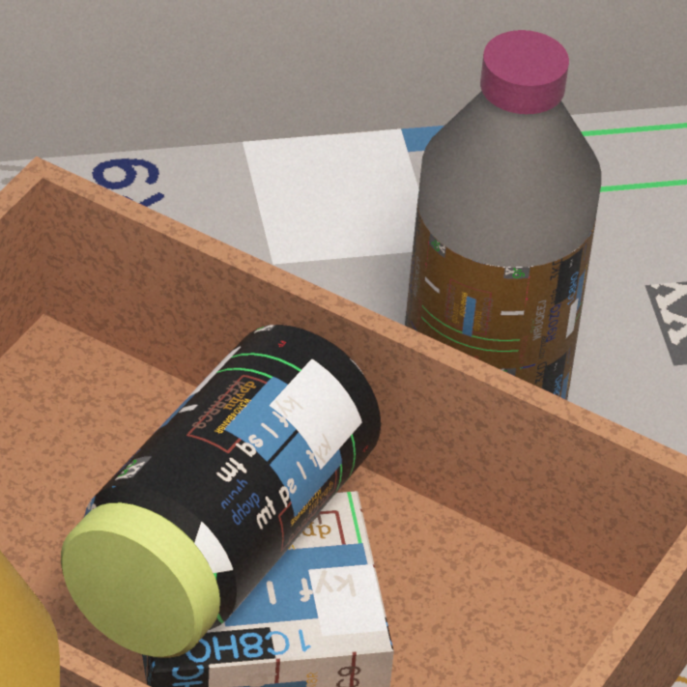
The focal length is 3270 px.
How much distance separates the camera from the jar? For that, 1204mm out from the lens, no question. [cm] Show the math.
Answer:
Depth = 120.4 cm (your figure)
Answer: 120.4 cm
